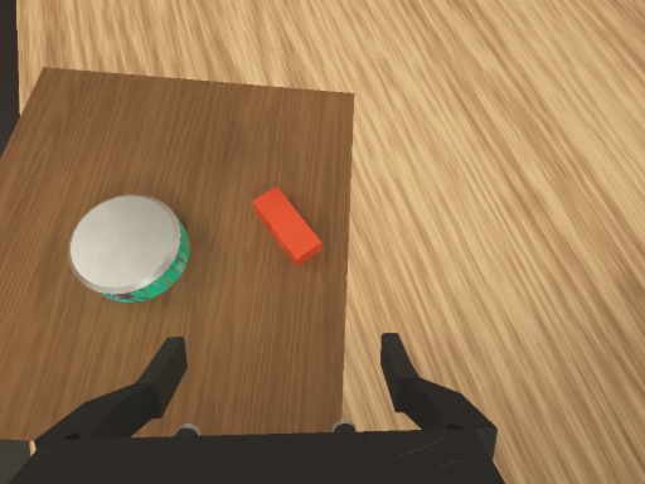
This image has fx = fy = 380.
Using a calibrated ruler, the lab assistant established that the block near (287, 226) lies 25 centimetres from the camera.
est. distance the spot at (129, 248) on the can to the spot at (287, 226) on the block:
10 centimetres
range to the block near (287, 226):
25 centimetres
